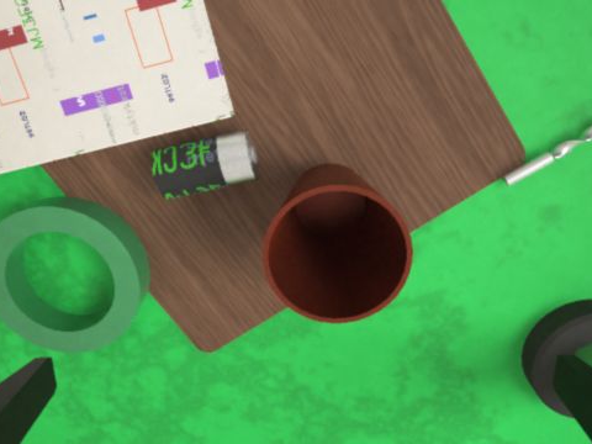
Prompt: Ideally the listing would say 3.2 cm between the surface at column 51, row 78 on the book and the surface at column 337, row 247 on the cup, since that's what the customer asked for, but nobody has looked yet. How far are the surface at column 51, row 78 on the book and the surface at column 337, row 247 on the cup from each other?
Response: Estimated: 20.8 cm.

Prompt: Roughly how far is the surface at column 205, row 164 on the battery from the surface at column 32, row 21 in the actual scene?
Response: Around 13.2 cm, point to point.

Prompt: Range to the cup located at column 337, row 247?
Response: Roughly 34.2 cm from the viewpoint.

